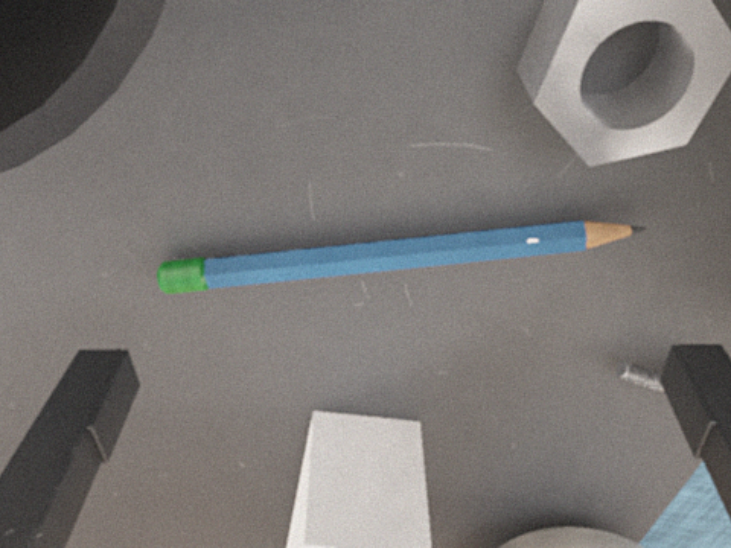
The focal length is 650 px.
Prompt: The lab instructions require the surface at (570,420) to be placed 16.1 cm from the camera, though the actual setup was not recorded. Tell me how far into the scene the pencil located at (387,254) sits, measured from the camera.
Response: 15 cm

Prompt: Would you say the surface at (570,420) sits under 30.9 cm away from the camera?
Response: yes

